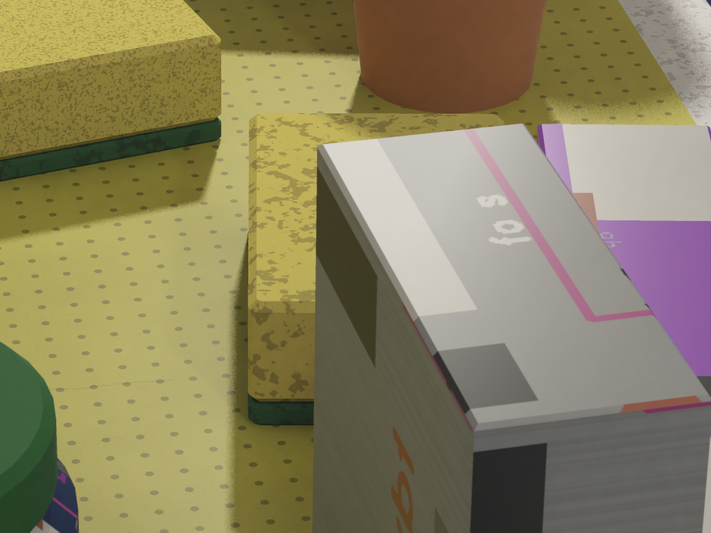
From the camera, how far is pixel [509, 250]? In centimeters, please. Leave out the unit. 51.5
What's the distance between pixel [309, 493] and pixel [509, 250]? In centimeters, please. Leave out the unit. 24.1
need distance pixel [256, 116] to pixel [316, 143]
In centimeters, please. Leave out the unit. 2.1
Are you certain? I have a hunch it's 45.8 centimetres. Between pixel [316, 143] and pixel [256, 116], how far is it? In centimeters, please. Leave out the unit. 2.1
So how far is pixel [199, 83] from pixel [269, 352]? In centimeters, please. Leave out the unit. 14.8
